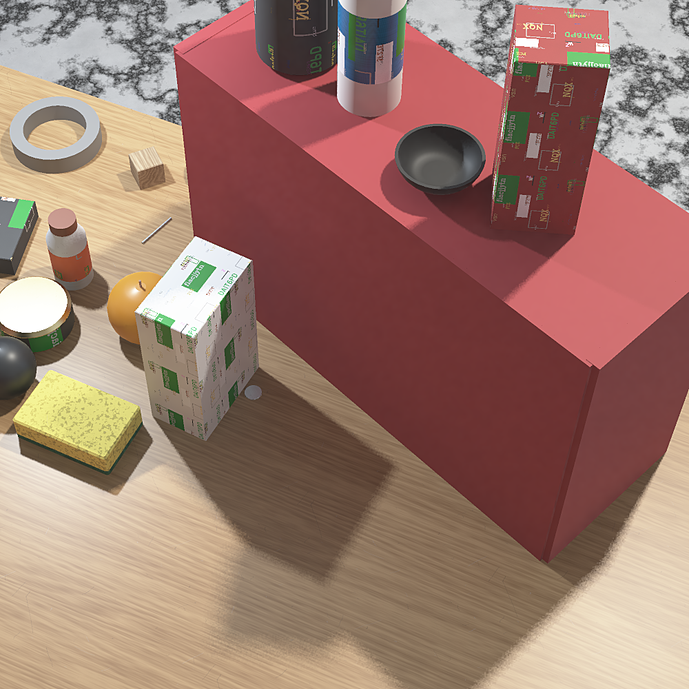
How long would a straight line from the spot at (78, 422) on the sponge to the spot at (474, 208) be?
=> 18.9 inches
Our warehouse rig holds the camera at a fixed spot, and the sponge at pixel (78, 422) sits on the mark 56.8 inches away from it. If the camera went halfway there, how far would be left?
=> 28.4 inches
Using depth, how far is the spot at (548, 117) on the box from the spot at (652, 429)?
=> 15.5 inches
